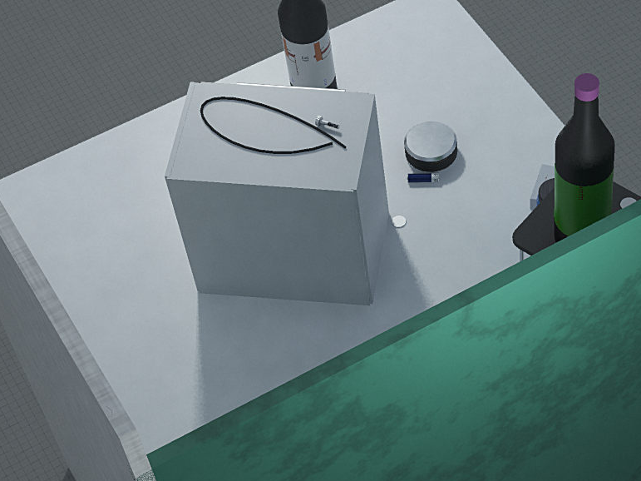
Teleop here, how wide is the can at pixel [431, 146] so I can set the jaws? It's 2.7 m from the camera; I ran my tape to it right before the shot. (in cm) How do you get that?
Depth = 270.0 cm, as given
Opposite edges: (404, 146), (456, 146)
Apparent span = 456 − 404 = 52 px
Focal length ≈ 1710 px
True span = depth × apparent span / focal length = 270.0 × 52 / 1710 = 8.2 cm
